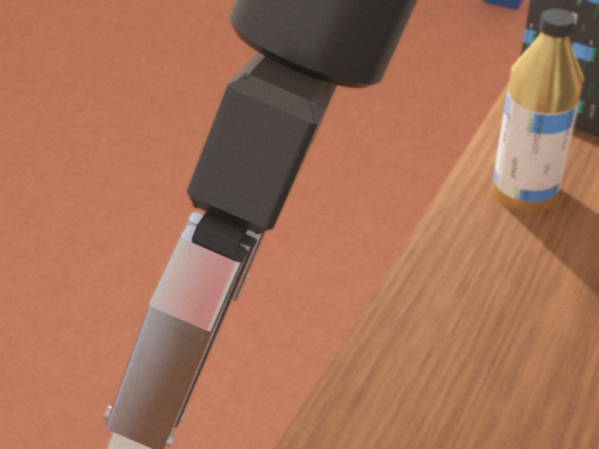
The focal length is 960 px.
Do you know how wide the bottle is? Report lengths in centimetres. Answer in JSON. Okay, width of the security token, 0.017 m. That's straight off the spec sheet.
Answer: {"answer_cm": 6.6}
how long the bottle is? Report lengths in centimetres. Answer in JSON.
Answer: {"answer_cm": 21.2}
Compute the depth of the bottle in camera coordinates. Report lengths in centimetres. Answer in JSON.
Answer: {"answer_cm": 91.3}
